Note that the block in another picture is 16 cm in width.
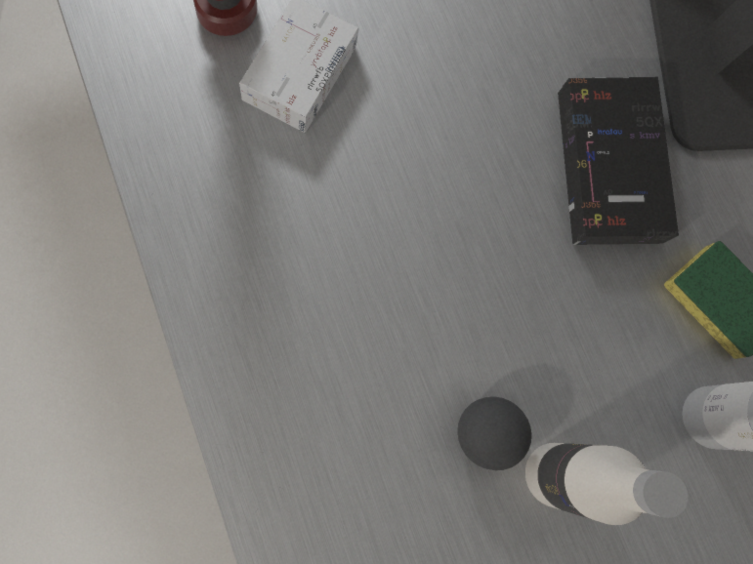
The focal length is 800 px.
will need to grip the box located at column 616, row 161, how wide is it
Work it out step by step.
Distance ≈ 81.0 cm
Edge pixels: (564, 165), (667, 155)
Size in pixels = sqrt((667 - 564)^2 + (165 - 155)^2) = 103 px
True size = distance * size in pixels / focal length = 81.0 * 103 / 800 = 10.4 cm
